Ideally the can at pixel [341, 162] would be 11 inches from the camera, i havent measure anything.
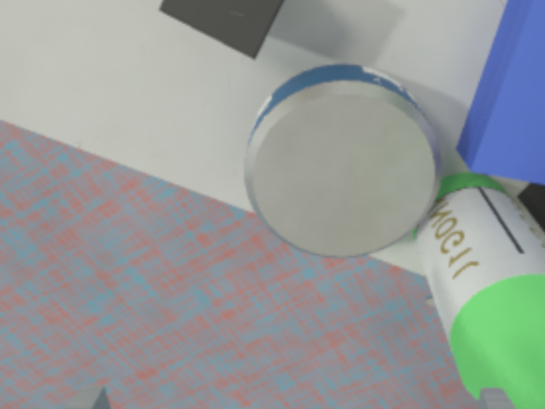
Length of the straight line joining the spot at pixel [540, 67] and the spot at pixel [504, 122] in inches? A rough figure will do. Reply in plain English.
About 1 inch, straight-line.
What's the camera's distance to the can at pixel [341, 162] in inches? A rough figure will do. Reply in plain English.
Close to 8 inches.
